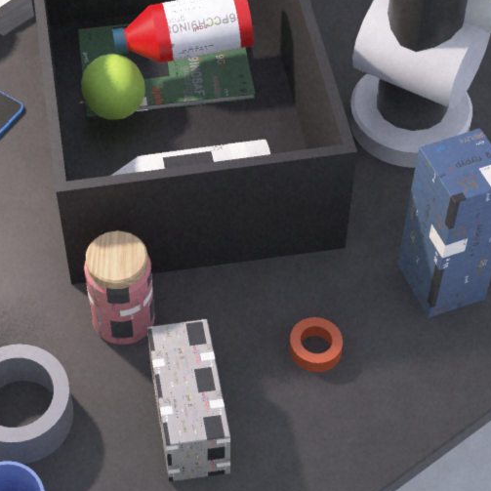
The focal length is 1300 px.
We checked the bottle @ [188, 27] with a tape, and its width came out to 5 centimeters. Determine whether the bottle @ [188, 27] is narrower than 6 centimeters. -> Yes
